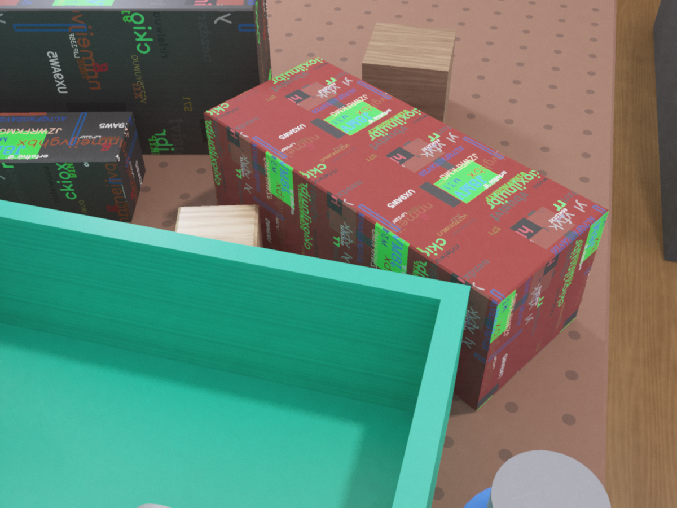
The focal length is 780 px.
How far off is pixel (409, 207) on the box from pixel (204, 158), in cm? 18
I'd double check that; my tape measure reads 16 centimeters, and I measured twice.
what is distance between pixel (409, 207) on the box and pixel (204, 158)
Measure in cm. 16
